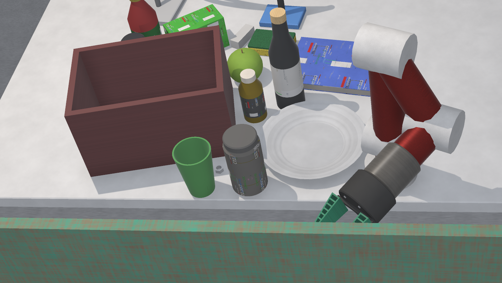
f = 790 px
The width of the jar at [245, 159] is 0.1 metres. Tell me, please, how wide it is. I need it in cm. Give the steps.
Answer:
Real span ≈ 10.0 cm, as given
There's nothing to calculate: the width is 10.0 cm.
